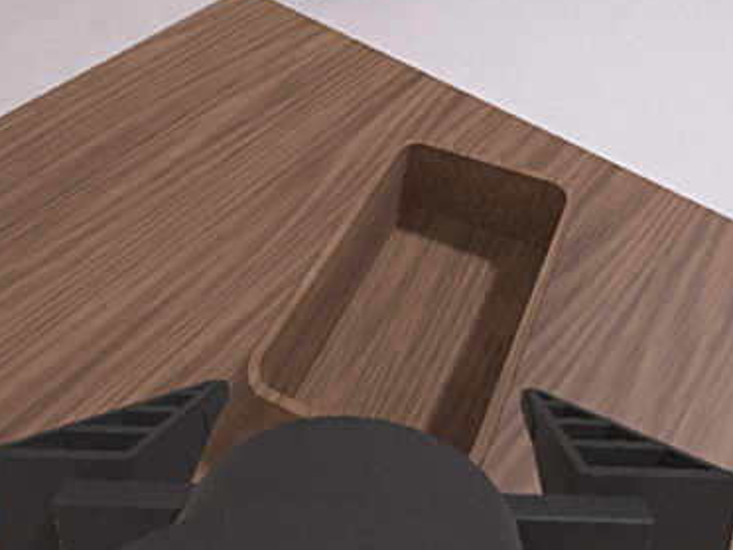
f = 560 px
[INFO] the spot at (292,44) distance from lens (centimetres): 44
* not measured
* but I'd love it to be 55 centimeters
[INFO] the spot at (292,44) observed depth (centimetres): 44
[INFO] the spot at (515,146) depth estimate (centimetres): 35
